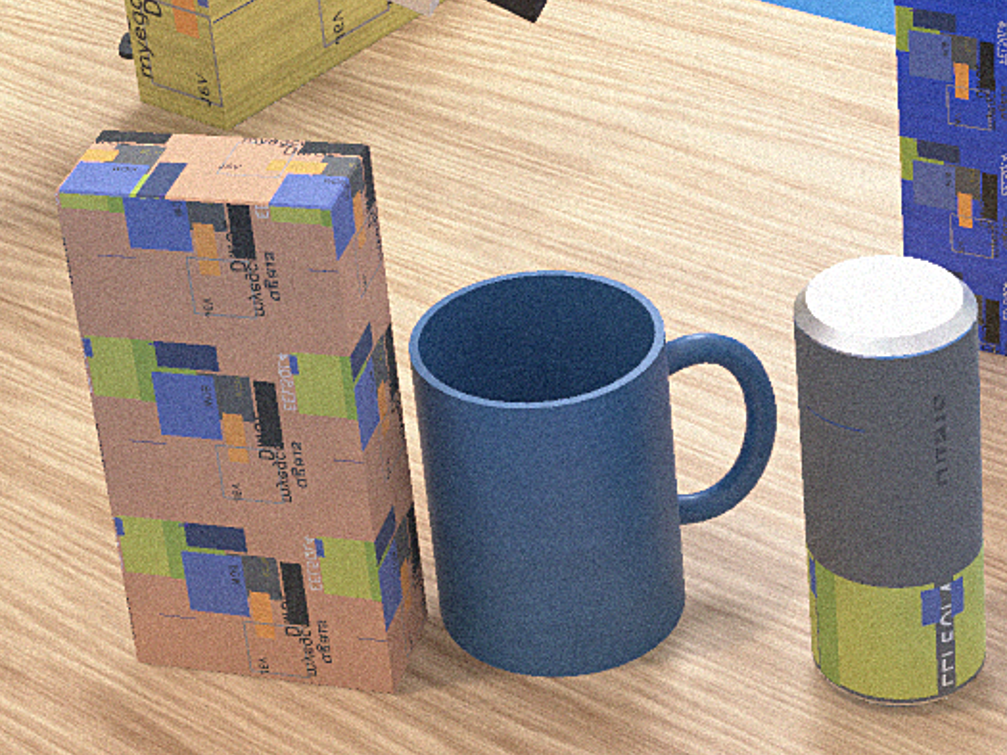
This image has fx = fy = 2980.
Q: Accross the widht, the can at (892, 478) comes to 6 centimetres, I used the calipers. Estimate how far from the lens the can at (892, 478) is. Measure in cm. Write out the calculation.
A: True size = 6.0 cm, as given
Opposite edges: (803, 485), (981, 478)
Apparent size = sqrt((981 - 803)^2 + (485 - 478)^2) = 178 px
Depth = focal length * true size / apparent size = 2980 * 6.0 / 178 = 100.4 cm
